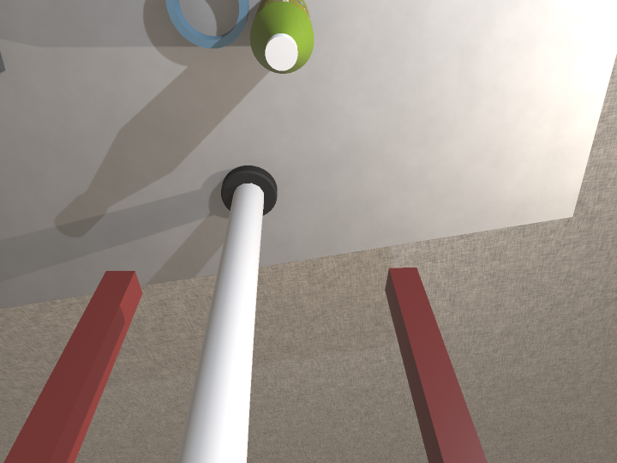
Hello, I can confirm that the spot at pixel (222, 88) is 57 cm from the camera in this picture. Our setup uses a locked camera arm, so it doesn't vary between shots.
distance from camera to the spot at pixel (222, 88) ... 57 cm
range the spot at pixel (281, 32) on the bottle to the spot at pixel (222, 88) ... 21 cm
